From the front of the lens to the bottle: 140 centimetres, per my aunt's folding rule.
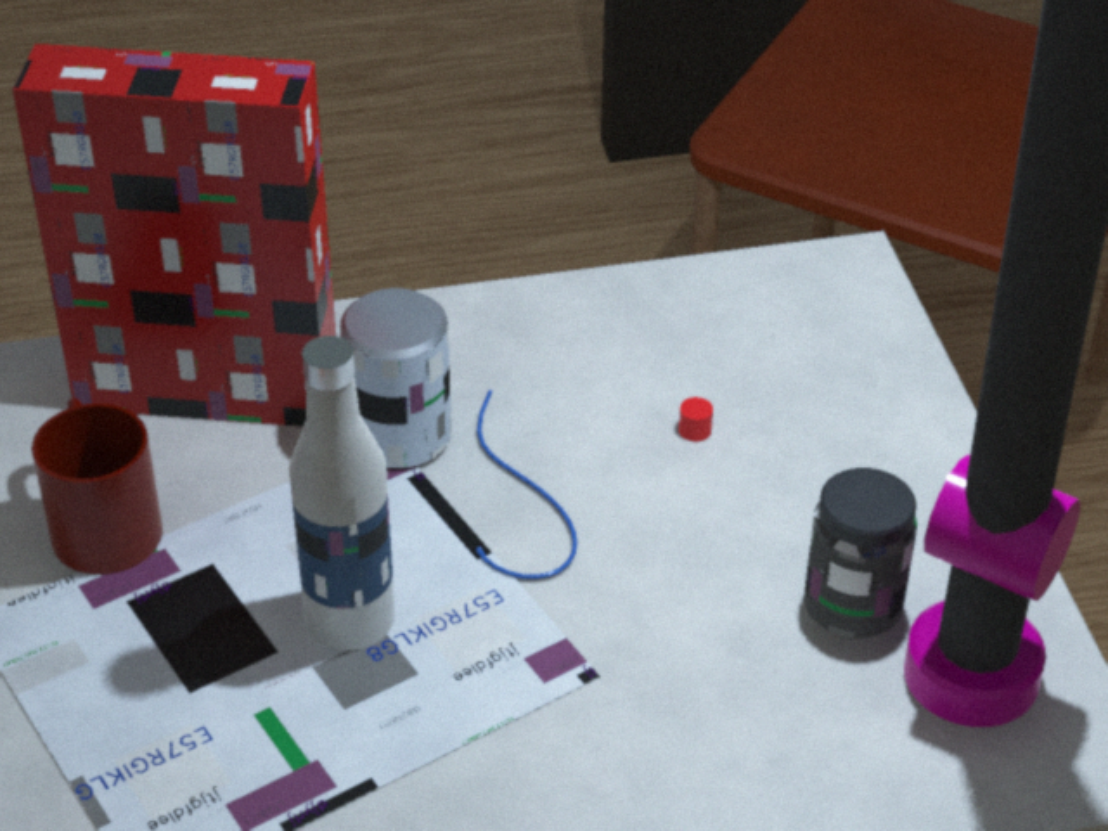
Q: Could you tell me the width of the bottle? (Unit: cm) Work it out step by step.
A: Depth = 140.0 cm (as stated)
Opposite edges: (291, 497), (386, 488)
Span in pixels = √((386 - 291)² + (497 - 488)²) = 95 px
Focal length ≈ 2200 px
Physical span = depth · span in pixels / focal length = 140.0 · 95 / 2200 = 6.0 cm
